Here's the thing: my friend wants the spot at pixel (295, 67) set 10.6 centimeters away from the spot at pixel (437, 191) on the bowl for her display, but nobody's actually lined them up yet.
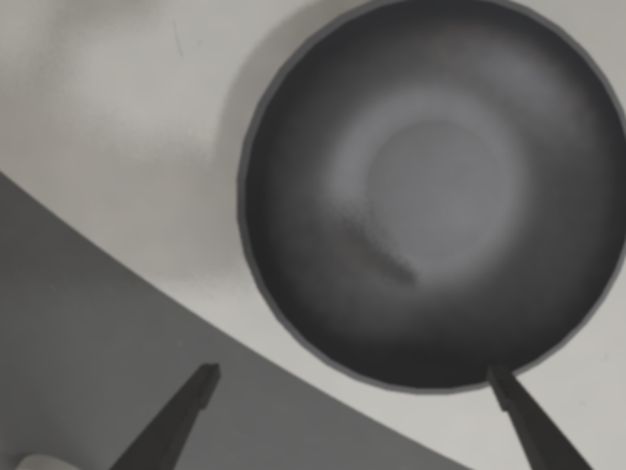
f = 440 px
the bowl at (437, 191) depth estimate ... 17.2 centimeters
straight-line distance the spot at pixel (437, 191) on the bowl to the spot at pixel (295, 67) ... 7.8 centimeters
